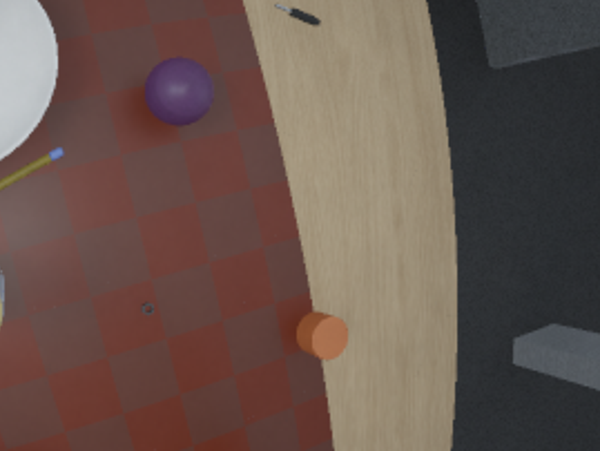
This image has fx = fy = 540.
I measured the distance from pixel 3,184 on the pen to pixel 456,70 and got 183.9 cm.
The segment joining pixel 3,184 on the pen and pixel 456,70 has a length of 183.9 cm.
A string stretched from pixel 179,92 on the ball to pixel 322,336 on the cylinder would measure 26.8 cm.
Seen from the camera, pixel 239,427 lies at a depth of 51.8 cm.
